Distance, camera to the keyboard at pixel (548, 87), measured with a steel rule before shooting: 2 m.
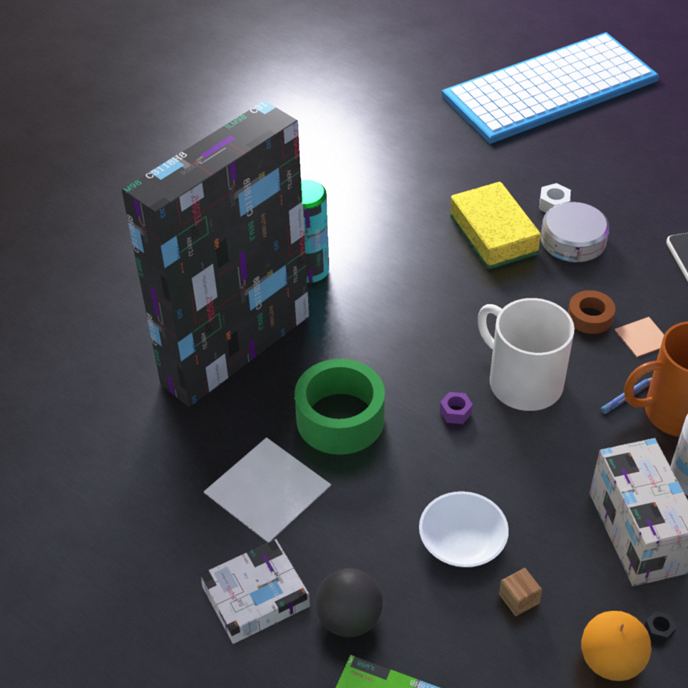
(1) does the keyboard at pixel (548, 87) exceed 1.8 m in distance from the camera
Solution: Yes.
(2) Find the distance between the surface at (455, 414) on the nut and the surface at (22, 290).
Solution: It comes to 0.7 m.
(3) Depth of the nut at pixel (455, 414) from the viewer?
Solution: The depth is 1.5 m.
